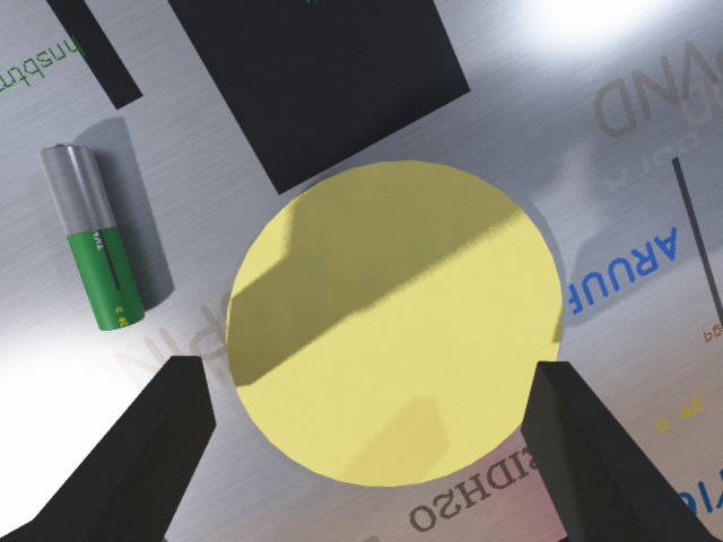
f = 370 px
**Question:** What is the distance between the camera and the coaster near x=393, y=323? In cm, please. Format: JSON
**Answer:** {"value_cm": 10.8}

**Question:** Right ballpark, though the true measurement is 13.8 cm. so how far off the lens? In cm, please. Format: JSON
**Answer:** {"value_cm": 13.8}

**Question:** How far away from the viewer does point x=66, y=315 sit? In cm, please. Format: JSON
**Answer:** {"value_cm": 12.9}

